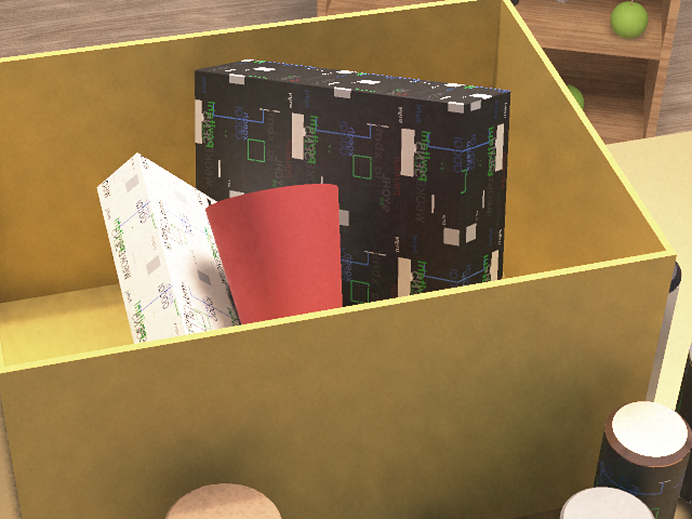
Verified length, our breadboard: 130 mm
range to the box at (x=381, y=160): 993 mm
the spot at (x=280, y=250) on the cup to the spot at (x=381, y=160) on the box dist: 108 mm
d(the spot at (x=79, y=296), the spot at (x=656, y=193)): 491 mm
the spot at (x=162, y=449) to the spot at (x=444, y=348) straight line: 176 mm
